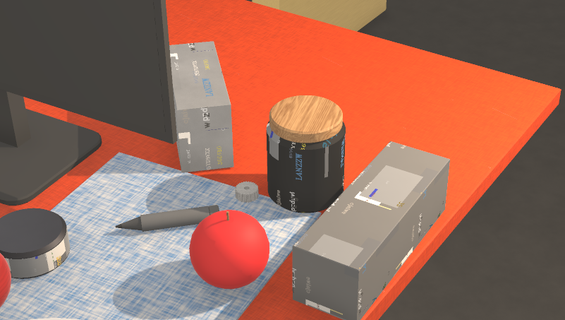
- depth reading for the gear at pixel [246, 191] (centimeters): 112.5
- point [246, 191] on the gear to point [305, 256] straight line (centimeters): 19.5
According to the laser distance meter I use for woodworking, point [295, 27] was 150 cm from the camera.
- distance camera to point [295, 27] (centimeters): 150
